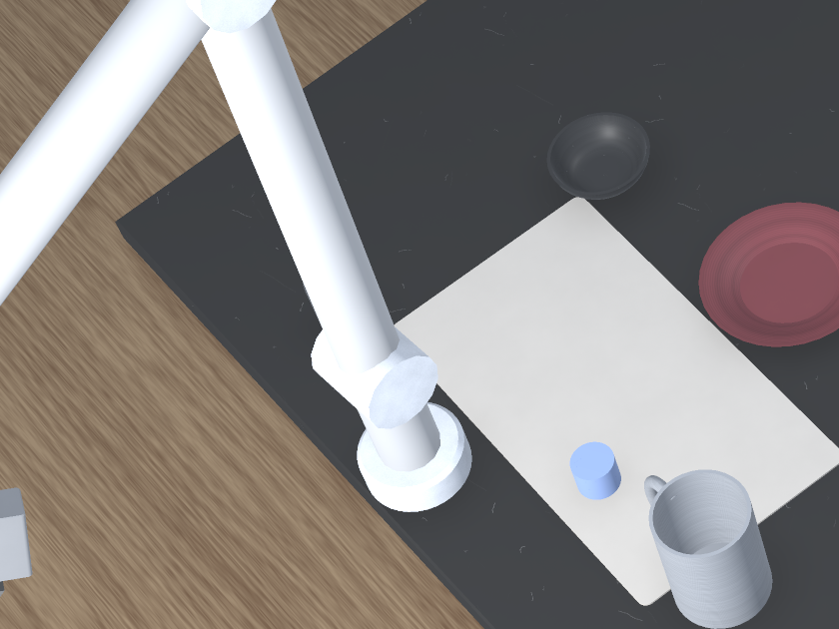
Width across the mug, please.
The mug: about 0.08 metres.
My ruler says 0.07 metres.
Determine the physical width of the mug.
The answer is 0.07 metres.
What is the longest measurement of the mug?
It's 0.12 metres long.
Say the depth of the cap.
That's 2.26 metres.
